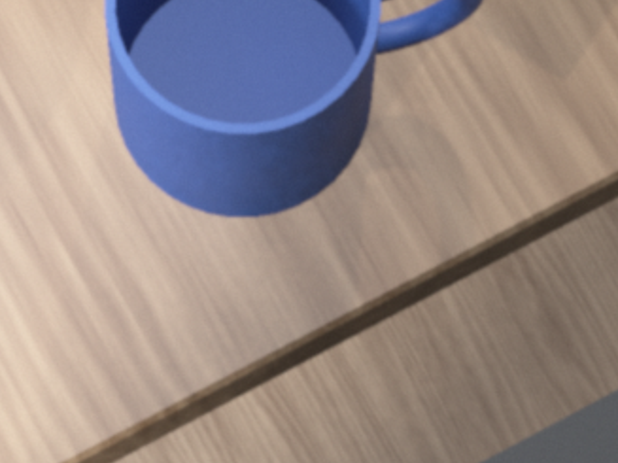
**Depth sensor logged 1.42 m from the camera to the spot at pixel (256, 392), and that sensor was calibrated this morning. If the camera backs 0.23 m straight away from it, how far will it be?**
1.65 m

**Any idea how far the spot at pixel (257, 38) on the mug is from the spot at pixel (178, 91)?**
0.02 m

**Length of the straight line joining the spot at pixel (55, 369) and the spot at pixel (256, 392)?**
0.47 m

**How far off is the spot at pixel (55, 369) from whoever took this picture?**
0.95 m

